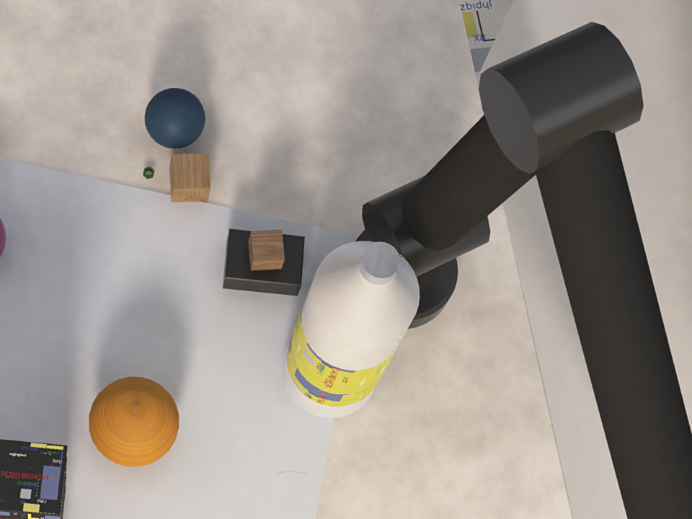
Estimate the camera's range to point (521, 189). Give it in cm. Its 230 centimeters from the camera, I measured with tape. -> Depth: 230 centimeters.
